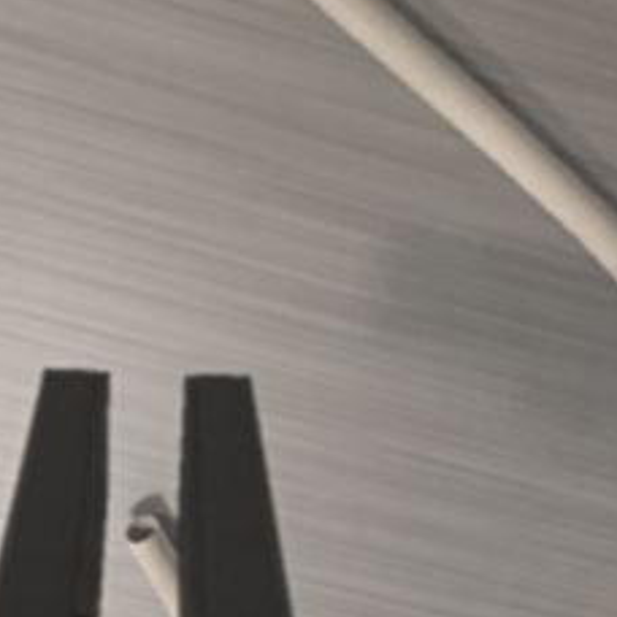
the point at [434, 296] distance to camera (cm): 18.4
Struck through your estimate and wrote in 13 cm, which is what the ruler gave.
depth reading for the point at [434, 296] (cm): 13
